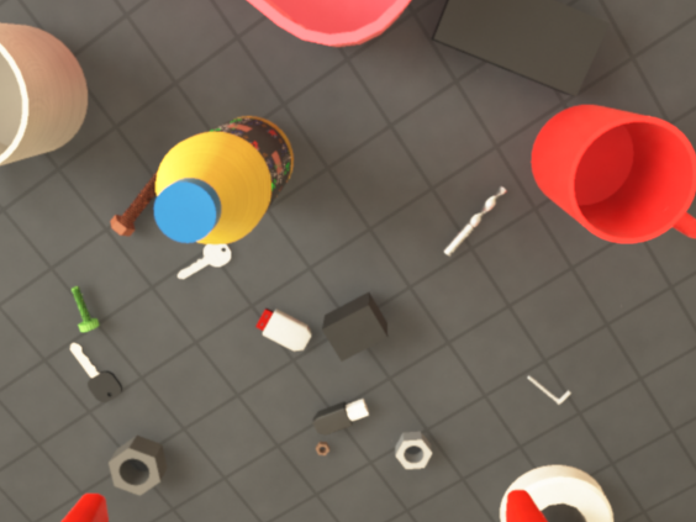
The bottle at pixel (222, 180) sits 36 cm from the camera.
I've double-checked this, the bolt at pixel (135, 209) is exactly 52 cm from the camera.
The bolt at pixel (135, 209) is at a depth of 52 cm.
